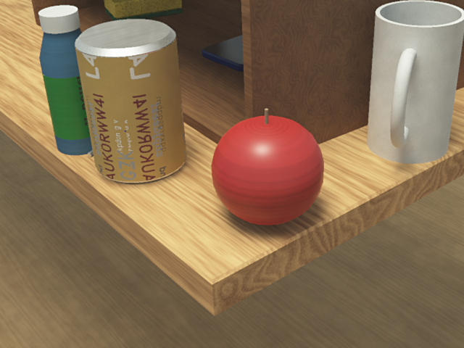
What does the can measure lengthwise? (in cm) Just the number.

12.6

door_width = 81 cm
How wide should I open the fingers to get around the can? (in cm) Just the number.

7.1

